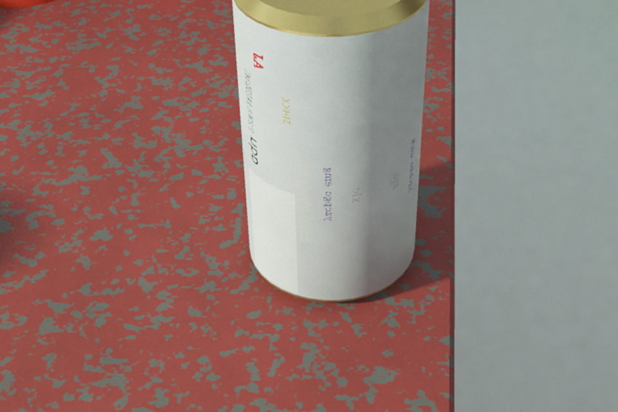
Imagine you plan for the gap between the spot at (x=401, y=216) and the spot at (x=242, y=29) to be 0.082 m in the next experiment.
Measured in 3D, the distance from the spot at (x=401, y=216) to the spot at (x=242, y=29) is 0.093 m.
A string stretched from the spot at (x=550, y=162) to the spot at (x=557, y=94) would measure 0.22 m.
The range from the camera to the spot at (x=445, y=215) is 0.433 m.
